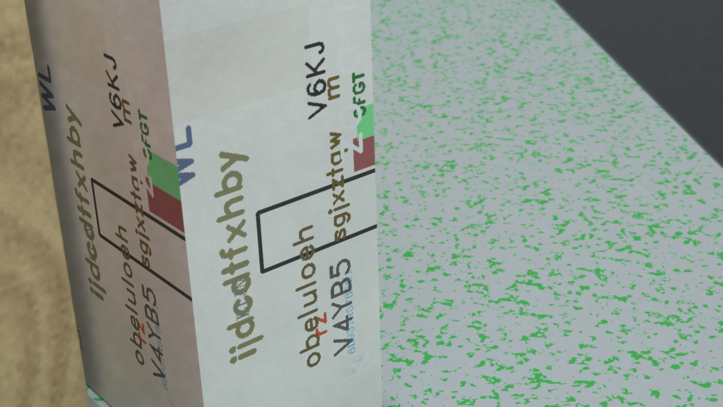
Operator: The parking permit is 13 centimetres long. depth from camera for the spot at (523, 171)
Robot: 56.4 centimetres
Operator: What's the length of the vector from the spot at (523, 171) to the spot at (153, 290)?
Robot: 26.6 centimetres
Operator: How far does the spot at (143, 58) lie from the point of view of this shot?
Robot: 30.1 centimetres
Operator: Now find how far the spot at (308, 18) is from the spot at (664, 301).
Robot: 20.7 centimetres
